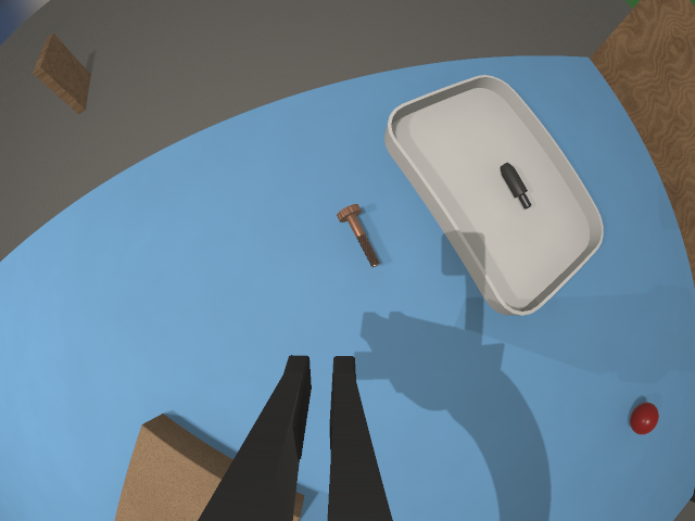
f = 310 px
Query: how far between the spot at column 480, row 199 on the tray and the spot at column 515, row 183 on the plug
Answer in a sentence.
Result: In the real scene, the spot at column 480, row 199 on the tray and the spot at column 515, row 183 on the plug are separated by 4 centimetres, point to point.
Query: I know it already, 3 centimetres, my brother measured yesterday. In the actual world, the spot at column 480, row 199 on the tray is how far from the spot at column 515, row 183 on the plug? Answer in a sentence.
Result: In the real scene, the spot at column 480, row 199 on the tray and the spot at column 515, row 183 on the plug are separated by 3 centimetres, point to point.
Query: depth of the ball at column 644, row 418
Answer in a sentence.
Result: Along the camera's viewing axis, the ball at column 644, row 418 is 16 centimetres out.
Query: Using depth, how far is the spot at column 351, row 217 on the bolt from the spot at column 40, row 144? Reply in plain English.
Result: Straight-line distance, the spot at column 351, row 217 on the bolt to the spot at column 40, row 144: 167 centimetres.
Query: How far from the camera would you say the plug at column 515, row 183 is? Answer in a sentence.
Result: The distance from the camera to the plug at column 515, row 183 is 20 centimetres.
